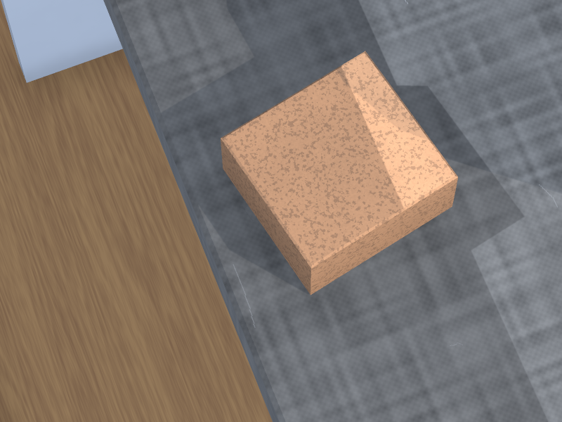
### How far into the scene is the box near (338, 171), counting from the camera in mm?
760 mm

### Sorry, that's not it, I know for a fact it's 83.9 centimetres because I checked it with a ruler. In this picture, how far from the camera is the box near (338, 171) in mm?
839 mm

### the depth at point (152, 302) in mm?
1865 mm

